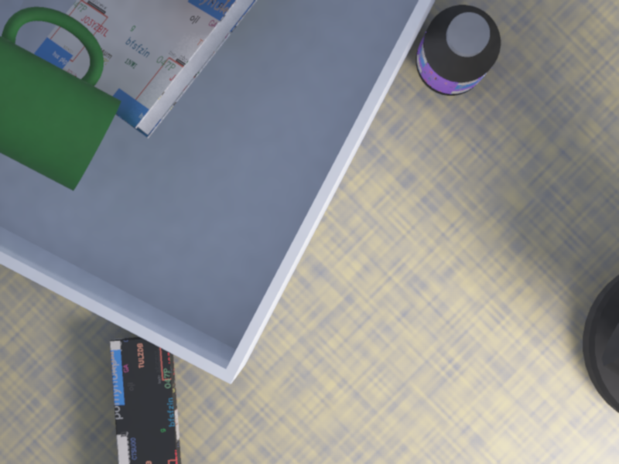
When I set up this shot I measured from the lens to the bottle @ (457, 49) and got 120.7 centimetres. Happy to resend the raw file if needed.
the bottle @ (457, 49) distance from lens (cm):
120.7
